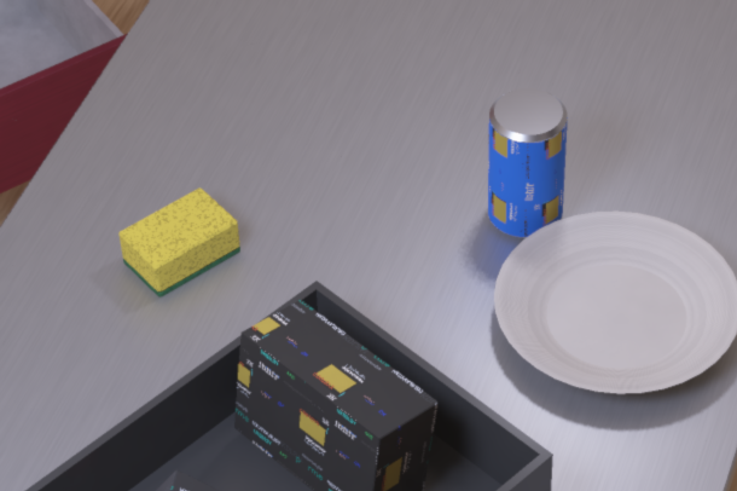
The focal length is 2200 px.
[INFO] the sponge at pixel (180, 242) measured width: 6 cm.
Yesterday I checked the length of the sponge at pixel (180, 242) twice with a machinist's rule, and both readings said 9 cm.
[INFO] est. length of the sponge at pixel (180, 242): 9 cm.
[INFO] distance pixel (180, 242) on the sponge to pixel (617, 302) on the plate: 36 cm.
